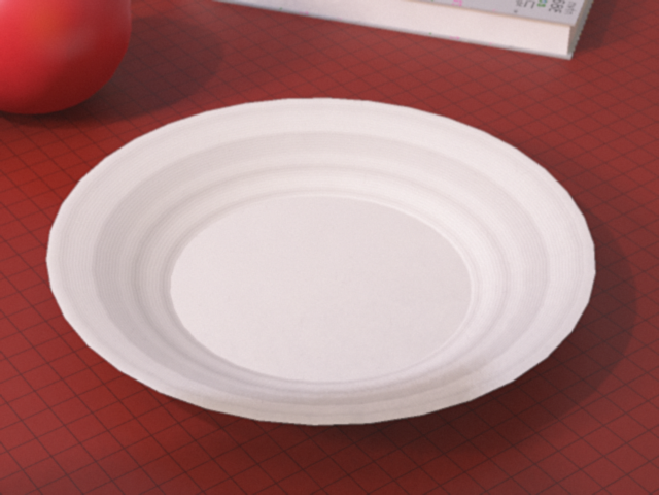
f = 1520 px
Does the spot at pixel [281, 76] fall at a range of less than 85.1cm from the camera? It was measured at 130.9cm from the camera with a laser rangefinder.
No
